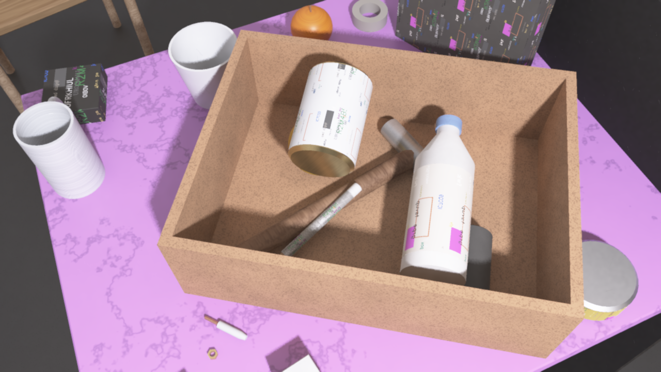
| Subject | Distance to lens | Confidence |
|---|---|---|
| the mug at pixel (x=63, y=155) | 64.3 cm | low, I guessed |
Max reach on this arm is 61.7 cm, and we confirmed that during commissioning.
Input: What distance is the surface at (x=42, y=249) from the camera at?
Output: 162.8 cm
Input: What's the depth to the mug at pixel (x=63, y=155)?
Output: 68.1 cm
